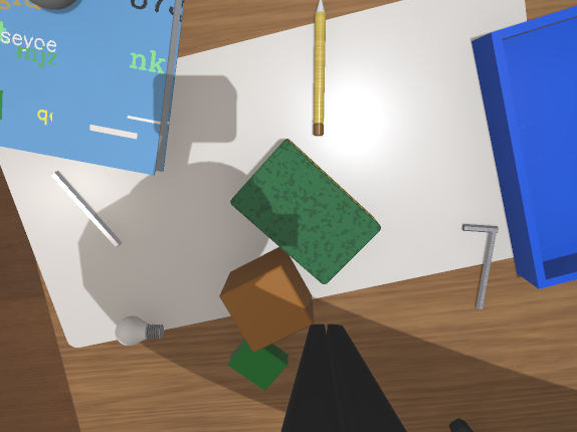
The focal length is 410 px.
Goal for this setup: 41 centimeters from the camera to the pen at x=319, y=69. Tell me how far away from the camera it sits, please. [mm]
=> 298 mm
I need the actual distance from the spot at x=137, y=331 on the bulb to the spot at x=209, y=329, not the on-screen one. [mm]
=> 60 mm
